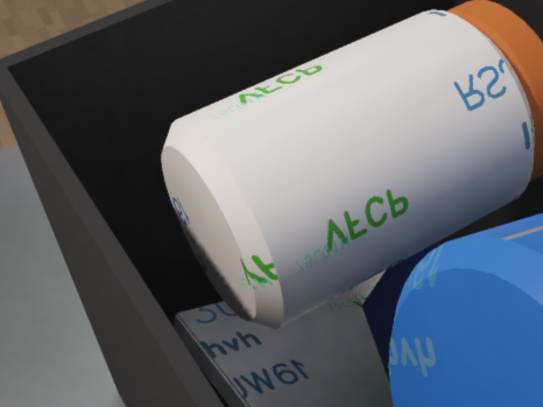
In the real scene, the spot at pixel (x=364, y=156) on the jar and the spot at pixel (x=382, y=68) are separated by 3.2 cm, point to point.
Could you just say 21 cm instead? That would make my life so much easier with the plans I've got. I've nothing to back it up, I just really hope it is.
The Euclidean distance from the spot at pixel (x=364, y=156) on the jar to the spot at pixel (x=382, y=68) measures 3.2 cm.
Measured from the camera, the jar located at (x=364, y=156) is 26.5 cm away.
